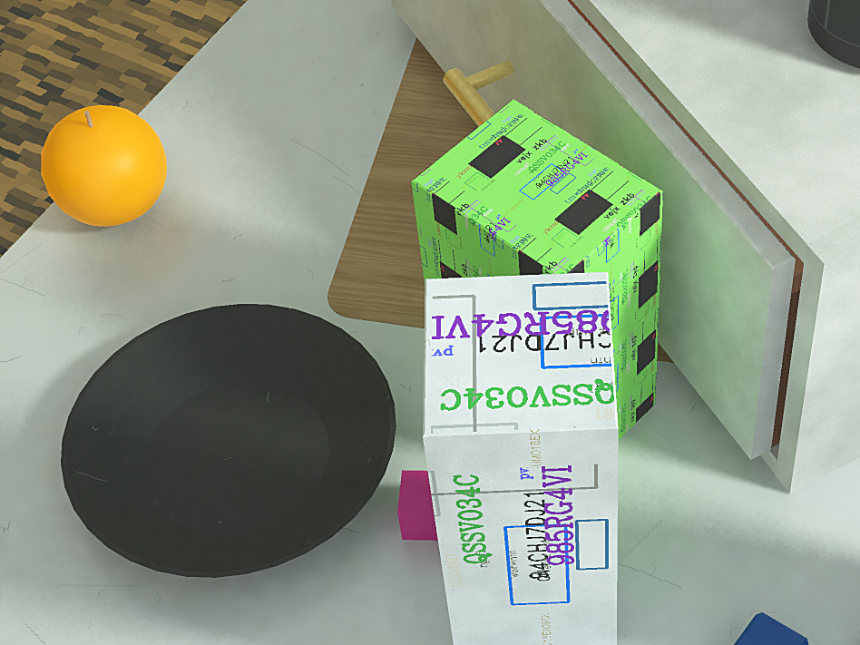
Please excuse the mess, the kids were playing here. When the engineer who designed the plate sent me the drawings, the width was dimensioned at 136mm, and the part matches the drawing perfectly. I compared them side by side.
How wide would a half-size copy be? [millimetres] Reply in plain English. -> It works out to 68mm.
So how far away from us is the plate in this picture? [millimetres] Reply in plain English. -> The plate is at a depth of 748mm.
